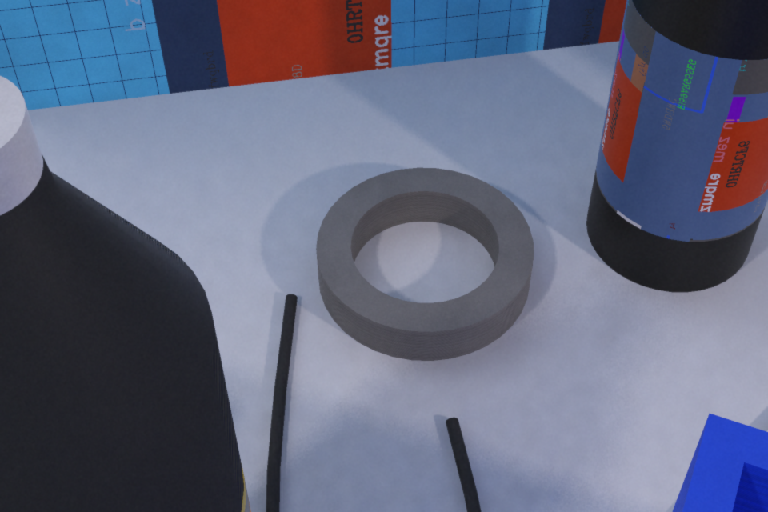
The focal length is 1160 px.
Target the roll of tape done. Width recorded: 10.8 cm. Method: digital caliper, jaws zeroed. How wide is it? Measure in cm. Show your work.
Physical size ≈ 10.8 cm (as stated)
No estimate is needed, so the answer is 10.8 cm.
